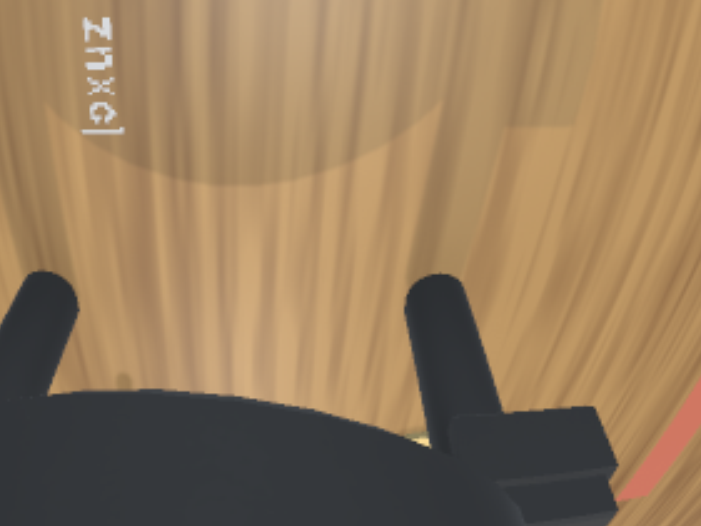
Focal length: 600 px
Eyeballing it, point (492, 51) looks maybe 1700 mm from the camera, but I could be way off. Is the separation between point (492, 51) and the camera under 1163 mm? yep
